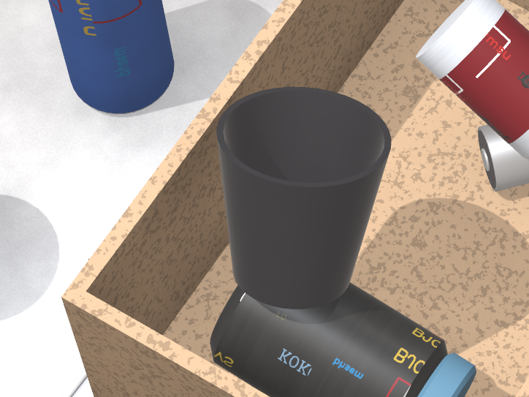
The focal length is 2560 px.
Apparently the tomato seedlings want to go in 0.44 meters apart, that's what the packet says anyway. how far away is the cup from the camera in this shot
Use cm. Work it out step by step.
Physical size ≈ 6.7 cm
Edge pixels: (225, 206), (378, 188)
Size in pixels = √((378 − 225)² + (206 − 188)²) = 154 px
Distance = focal length × physical size ÷ size in pixels = 2560 × 6.7 ÷ 154 = 111.4 cm
